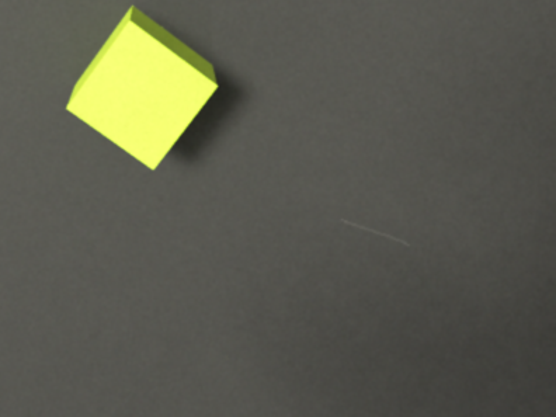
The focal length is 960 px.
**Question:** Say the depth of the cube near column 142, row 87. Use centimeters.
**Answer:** about 26.2 centimetres

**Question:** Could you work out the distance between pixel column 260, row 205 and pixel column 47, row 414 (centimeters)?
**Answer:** about 10.5 centimetres

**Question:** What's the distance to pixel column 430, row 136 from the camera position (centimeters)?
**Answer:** about 30.7 centimetres

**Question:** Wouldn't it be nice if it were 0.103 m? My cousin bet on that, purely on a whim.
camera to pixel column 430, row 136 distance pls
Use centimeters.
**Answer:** about 30.7 centimetres

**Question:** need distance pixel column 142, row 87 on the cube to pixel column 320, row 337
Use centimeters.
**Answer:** about 11.3 centimetres

